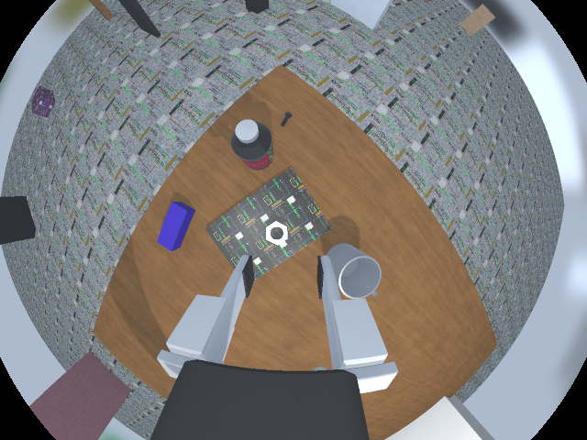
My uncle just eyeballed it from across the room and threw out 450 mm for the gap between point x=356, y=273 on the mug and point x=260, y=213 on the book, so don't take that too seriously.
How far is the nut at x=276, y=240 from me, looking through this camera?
~364 mm
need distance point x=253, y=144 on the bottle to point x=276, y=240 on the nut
~177 mm
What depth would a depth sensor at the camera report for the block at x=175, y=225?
~341 mm
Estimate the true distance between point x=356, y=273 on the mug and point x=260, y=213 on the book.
~227 mm
